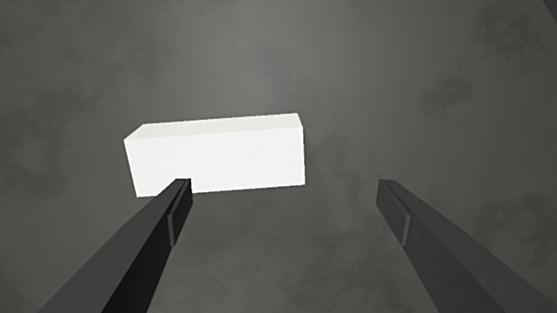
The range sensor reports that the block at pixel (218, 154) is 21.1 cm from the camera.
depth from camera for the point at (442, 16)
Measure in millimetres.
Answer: About 222 mm.
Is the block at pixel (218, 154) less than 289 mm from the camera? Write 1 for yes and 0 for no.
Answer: 1
